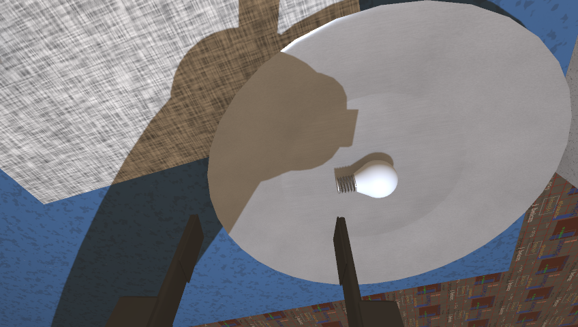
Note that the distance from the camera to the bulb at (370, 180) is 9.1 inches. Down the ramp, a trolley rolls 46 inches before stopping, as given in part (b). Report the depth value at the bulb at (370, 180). 9.1 inches.
